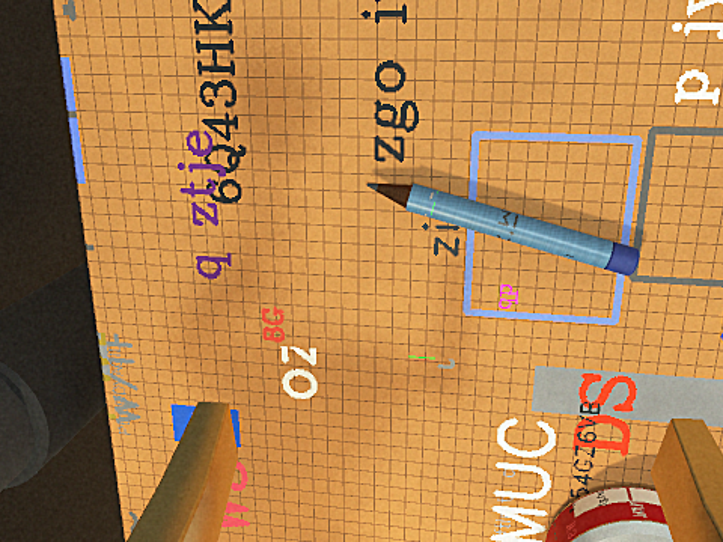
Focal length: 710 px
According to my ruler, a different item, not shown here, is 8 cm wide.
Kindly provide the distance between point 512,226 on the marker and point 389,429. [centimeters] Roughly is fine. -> 13
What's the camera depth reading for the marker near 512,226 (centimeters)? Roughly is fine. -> 31
